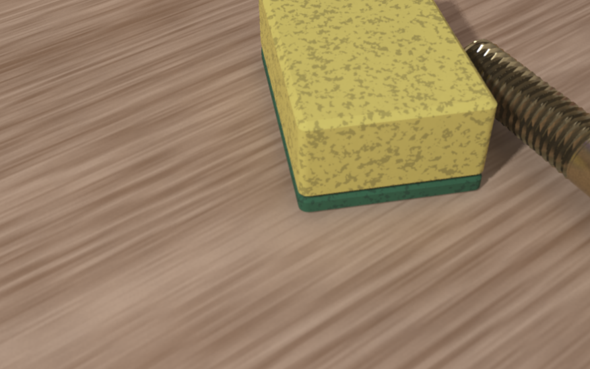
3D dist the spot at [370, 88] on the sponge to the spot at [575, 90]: 10 centimeters
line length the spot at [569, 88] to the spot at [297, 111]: 12.1 centimeters
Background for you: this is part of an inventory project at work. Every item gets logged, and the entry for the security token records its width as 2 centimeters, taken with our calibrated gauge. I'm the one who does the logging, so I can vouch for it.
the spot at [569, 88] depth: 27.9 centimeters
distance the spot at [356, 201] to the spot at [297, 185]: 1.9 centimeters
